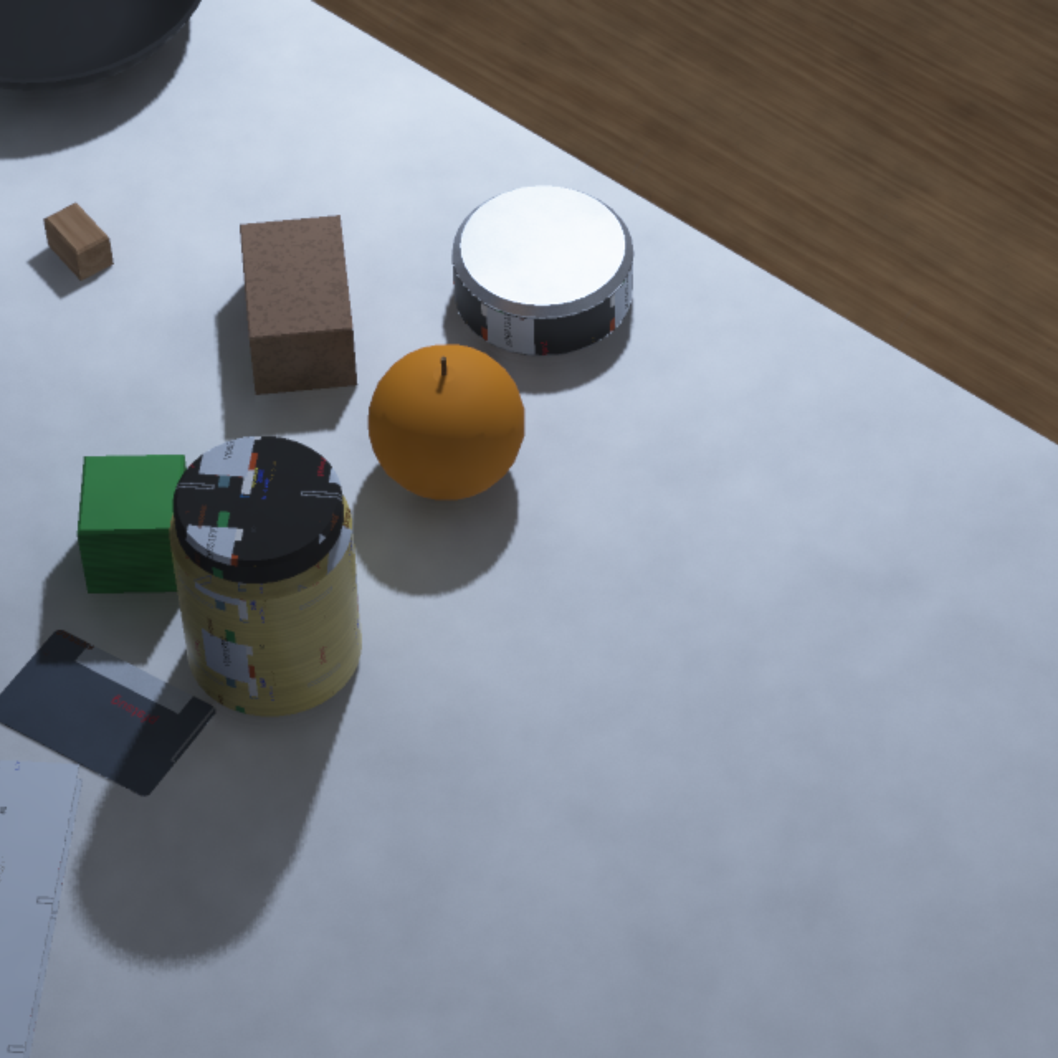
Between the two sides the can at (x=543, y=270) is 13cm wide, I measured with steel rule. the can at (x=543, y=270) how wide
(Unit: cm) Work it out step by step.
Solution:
Actual size = 13.0 cm (from the question)
Answer: 13.0 cm
